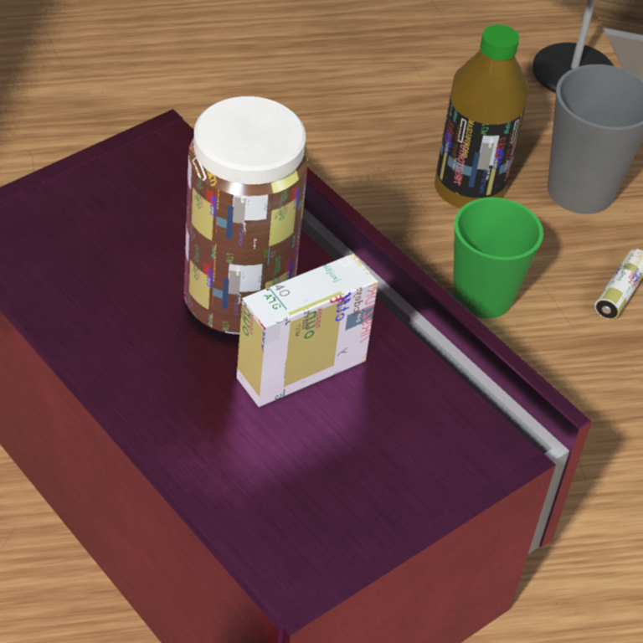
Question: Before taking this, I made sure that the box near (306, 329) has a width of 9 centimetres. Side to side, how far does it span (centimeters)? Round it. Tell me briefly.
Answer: The width of the box near (306, 329) is 9 centimetres.

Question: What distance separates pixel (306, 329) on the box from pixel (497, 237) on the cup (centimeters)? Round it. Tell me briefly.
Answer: Pixel (306, 329) on the box and pixel (497, 237) on the cup are 36 centimetres apart.

